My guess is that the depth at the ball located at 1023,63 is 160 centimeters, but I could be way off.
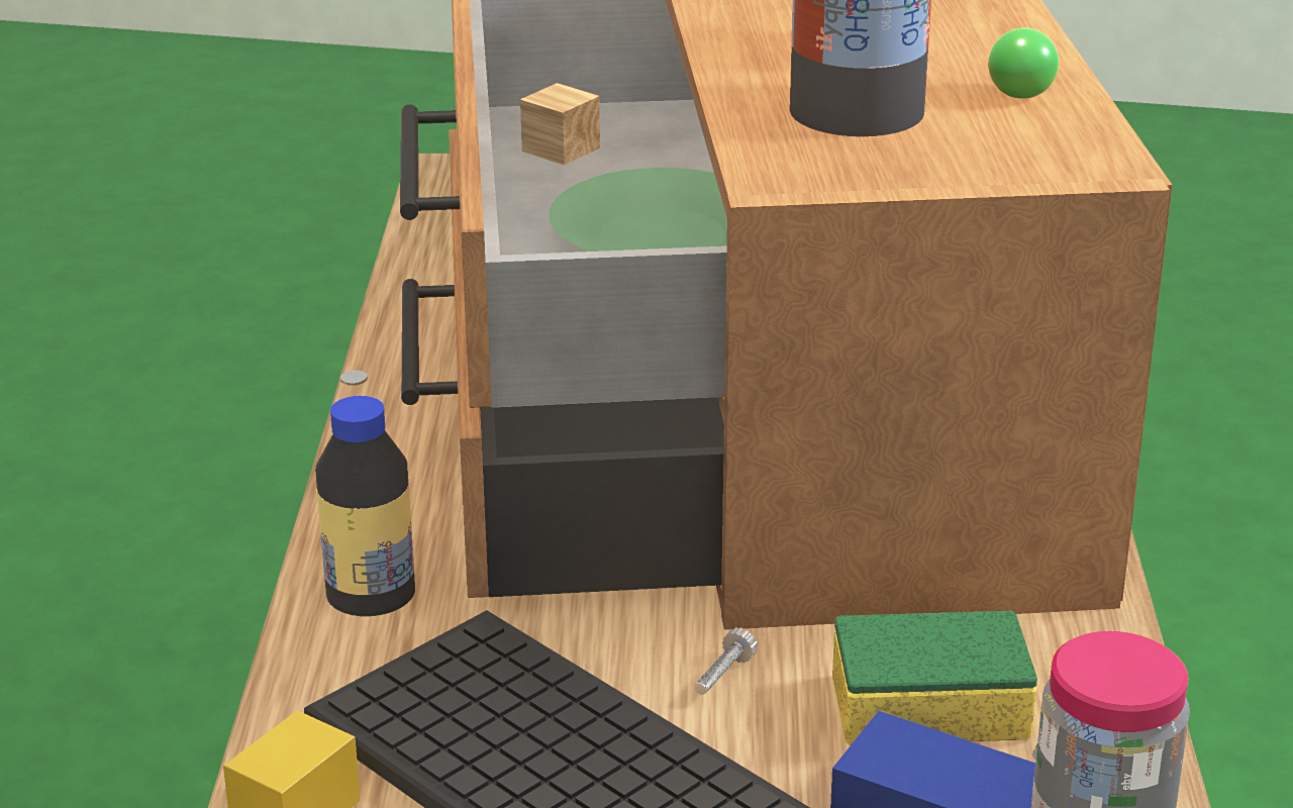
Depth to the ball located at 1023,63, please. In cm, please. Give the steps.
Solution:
Real size ≈ 3.9 cm
Edges: (998, 88), (1048, 38)
Apparent size = √((1048 - 998)² + (88 - 38)²) = 71 px
Focal length ≈ 2290 px
Depth = focal length × real size / apparent size = 2290 × 3.9 / 71 = 125.8 cm
